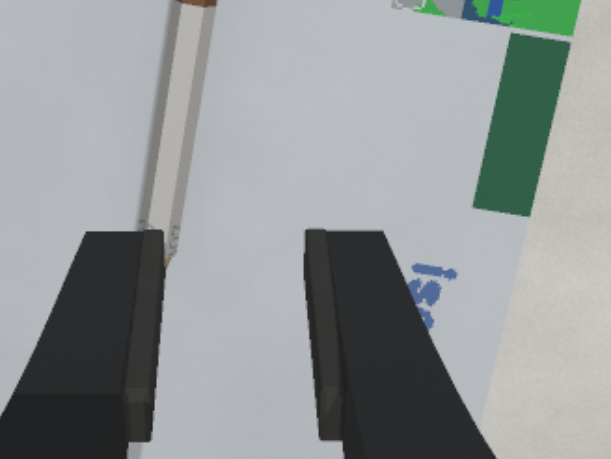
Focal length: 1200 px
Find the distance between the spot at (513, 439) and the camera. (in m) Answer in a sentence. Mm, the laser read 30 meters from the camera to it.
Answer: I think there's been a mix-up: it looks like 0.288 meters, not 30 meters.
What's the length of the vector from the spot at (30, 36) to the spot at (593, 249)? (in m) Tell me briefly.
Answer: Straight line: 0.133 meters.
